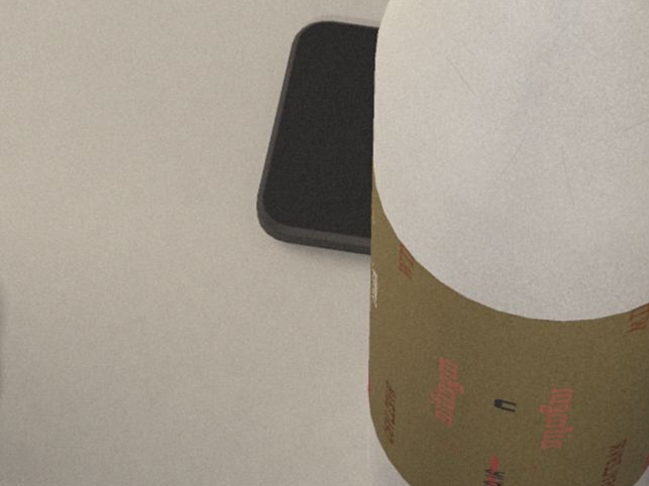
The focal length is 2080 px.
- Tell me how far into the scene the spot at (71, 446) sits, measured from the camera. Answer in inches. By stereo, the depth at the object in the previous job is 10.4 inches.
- I'd say 22.3 inches.
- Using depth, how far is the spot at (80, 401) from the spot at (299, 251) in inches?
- Approximately 3 inches.
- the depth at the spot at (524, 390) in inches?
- It's 17.5 inches away.
